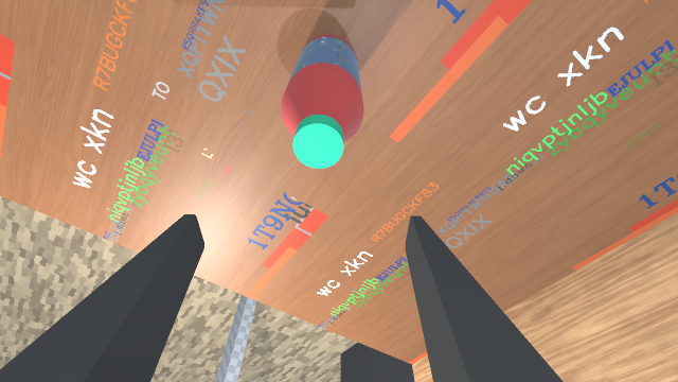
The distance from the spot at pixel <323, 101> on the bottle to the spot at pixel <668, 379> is 0.52 metres.
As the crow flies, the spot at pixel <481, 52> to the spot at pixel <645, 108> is 0.203 metres.
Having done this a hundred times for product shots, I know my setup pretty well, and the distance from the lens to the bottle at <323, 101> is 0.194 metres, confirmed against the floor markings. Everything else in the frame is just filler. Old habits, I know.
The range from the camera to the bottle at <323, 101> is 0.194 metres.
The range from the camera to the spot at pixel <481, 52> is 0.308 metres.
